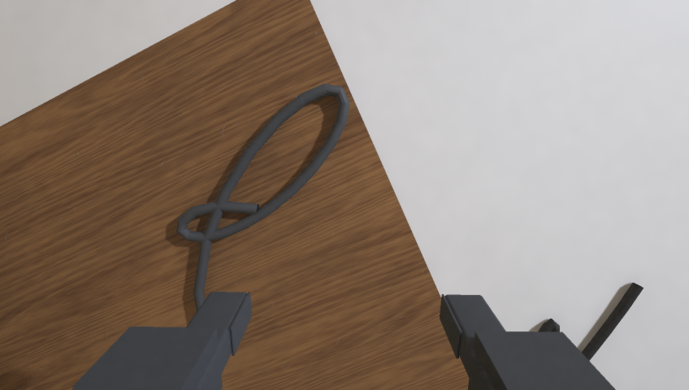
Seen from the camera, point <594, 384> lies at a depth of 3 in.
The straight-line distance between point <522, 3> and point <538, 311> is 7.4 in.
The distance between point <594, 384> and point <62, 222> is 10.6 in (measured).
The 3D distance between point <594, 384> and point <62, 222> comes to 10.6 in.
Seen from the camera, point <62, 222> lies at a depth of 8.4 in.
